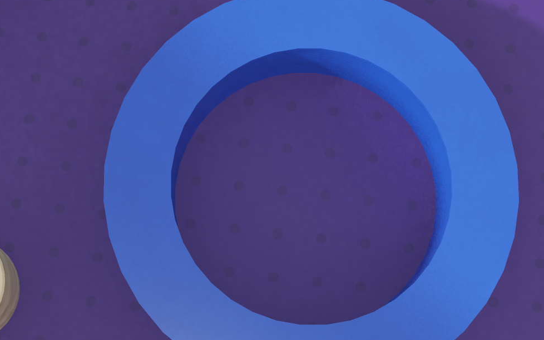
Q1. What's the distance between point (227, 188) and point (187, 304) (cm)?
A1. Straight line: 4.4 cm.

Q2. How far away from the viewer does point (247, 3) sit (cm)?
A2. Its depth is about 31.4 cm.

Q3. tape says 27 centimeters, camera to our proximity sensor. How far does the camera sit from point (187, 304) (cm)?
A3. About 29.7 cm from the camera.

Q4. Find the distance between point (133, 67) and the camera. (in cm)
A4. About 33.4 cm from the camera.

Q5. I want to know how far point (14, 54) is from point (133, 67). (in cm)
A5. Looks like 3.6 cm.

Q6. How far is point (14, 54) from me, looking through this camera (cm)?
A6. 33.3 cm from the camera.

